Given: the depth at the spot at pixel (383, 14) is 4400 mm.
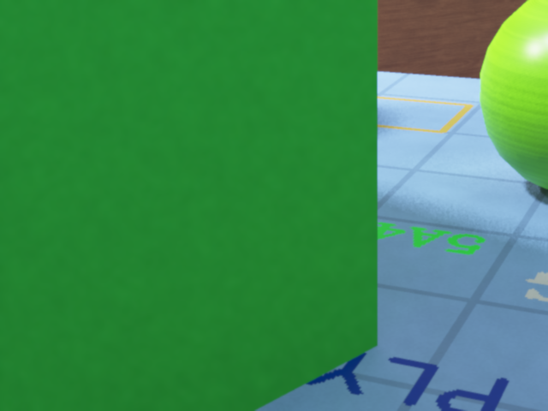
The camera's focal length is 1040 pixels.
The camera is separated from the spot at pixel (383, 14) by 4400 mm.
